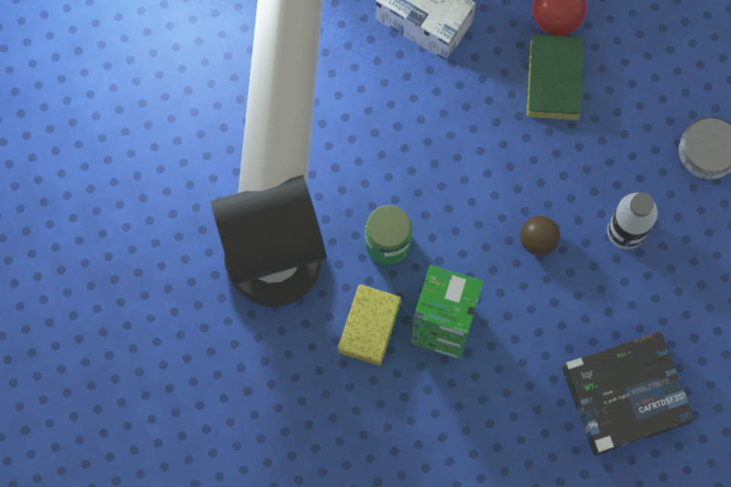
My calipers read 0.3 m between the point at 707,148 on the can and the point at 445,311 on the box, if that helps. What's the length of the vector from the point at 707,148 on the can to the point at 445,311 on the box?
0.3 m
